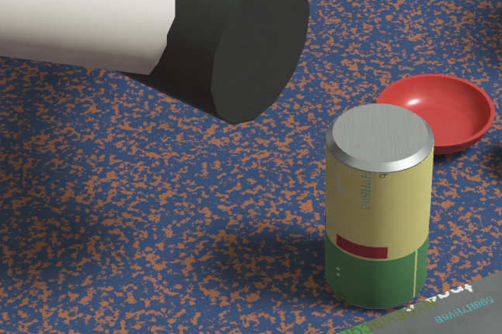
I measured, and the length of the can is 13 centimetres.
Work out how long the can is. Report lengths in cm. 13 centimetres.
